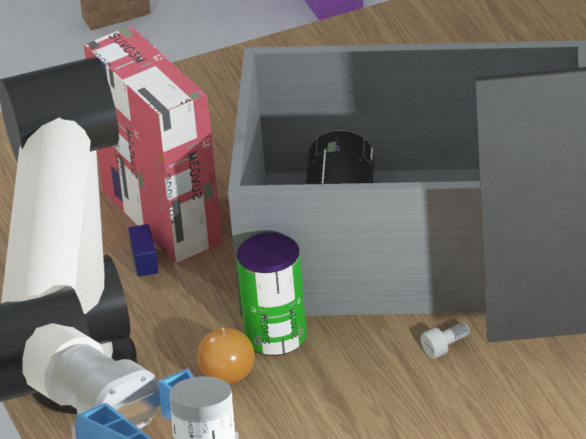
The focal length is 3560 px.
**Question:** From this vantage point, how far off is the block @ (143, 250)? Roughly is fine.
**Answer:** 13 ft

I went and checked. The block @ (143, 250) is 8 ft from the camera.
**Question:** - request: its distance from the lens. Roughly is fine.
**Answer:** 8 ft

